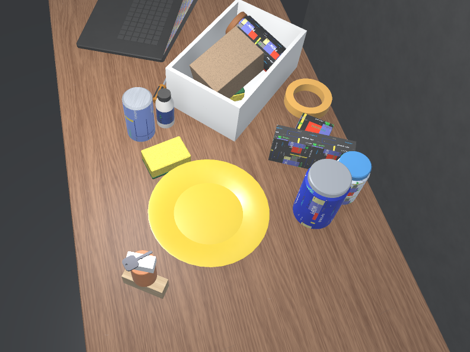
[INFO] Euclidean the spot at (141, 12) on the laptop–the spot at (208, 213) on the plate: 65.5 cm.
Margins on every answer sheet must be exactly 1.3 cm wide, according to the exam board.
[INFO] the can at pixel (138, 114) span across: 6.3 cm.
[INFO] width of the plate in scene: 25.6 cm.
